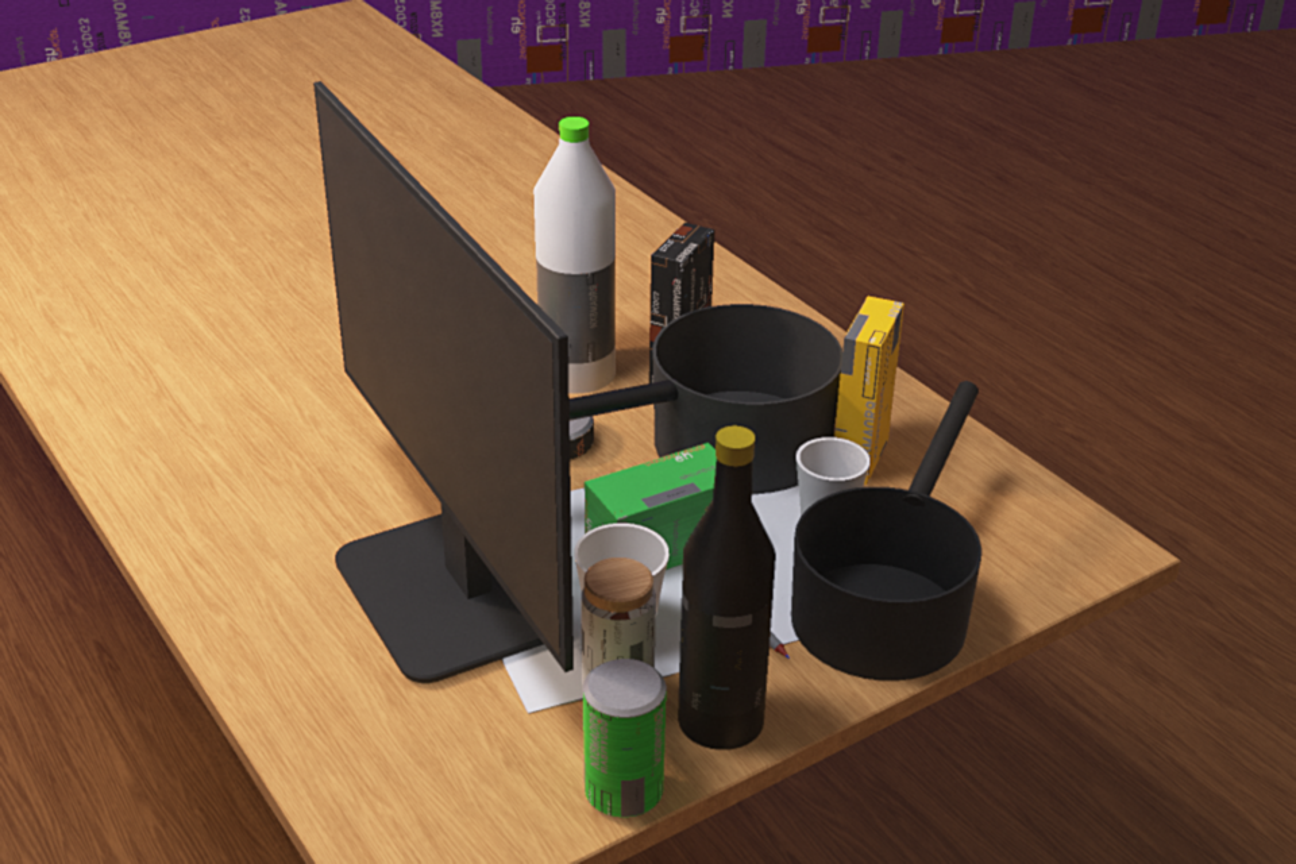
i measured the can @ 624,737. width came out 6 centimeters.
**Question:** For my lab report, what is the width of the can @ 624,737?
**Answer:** It's 6 centimeters.

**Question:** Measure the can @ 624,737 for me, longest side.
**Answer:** 12 centimeters end to end.

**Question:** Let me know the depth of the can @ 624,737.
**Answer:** 121 centimeters.

